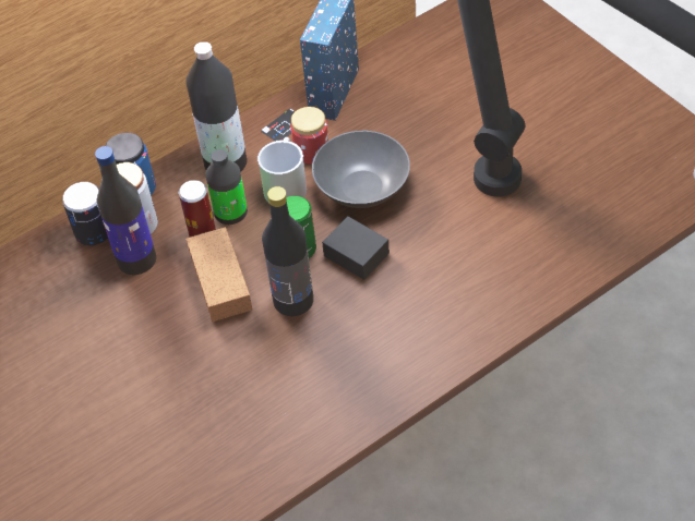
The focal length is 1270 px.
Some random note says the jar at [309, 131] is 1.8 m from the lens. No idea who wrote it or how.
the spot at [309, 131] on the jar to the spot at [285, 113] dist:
0.2 m
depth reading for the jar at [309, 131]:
2.5 m
